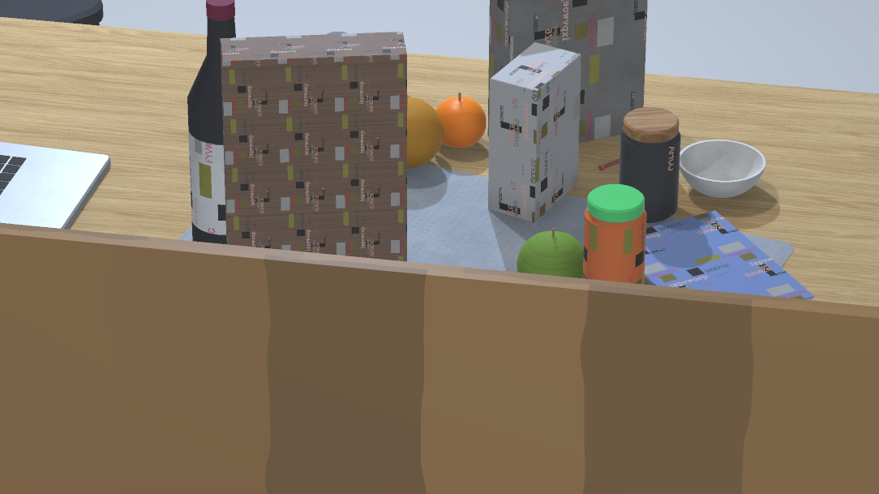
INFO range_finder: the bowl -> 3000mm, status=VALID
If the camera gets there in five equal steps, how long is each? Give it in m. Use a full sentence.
Going by the figure you gave, it's 0.6 m.

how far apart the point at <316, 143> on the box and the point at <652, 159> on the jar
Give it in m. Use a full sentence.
The straight-line distance between the point at <316, 143> on the box and the point at <652, 159> on the jar is 0.33 m.

